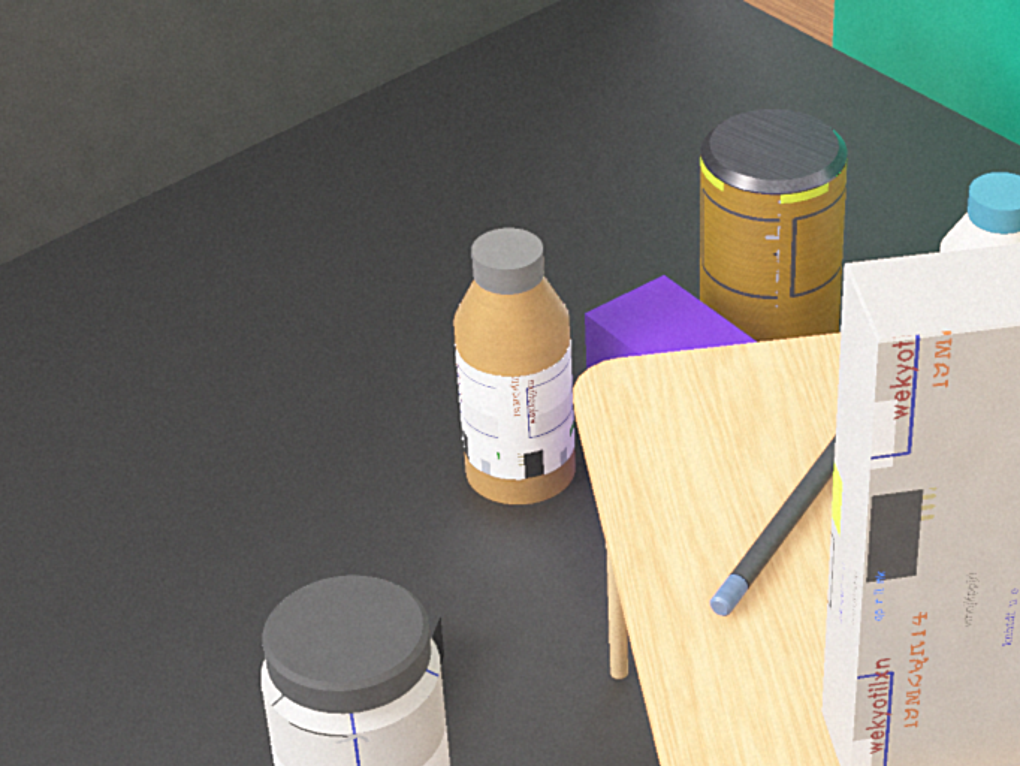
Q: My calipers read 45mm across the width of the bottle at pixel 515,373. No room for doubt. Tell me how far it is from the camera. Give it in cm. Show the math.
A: Real span = 4.5 cm (as stated)
Edges: (458, 369), (570, 363)
Span in the image = √((570 - 458)² + (369 - 363)²) = 112 px
Focal length ≈ 2490 px
Distance = focal length × real span / span in the image = 2490 × 4.5 / 112 = 100.0 cm
